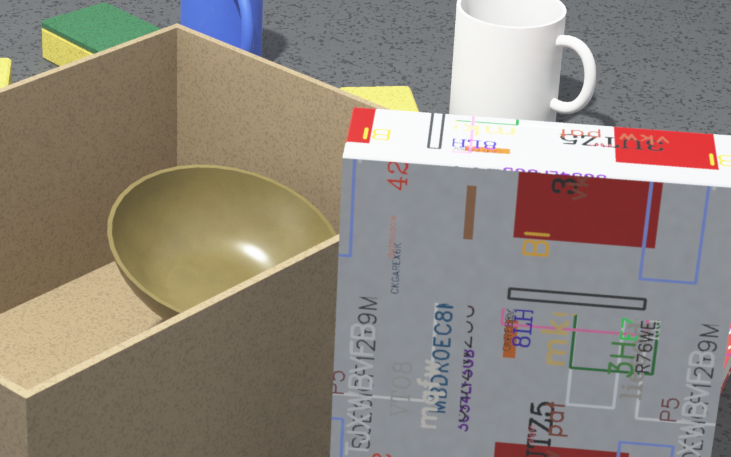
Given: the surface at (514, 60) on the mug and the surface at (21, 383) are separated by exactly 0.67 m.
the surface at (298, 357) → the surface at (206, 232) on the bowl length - 0.263 m
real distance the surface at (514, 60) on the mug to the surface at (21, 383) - 0.67 m
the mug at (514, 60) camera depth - 2.102 m
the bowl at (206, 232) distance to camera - 1.736 m
